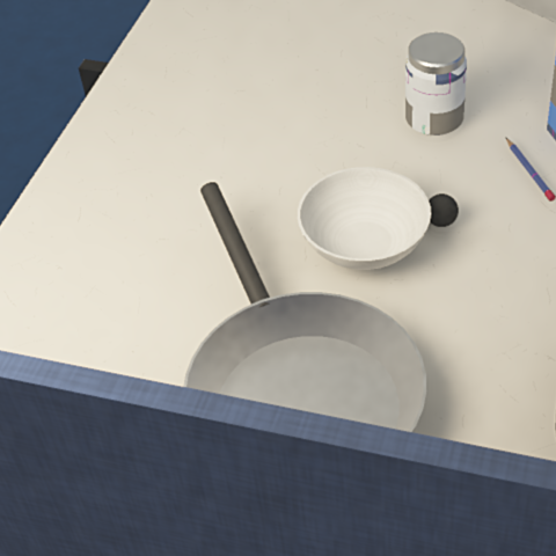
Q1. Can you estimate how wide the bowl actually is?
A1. around 0.5 feet

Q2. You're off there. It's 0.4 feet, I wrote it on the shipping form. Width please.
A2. 0.4 feet

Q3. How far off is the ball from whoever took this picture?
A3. around 3.5 feet

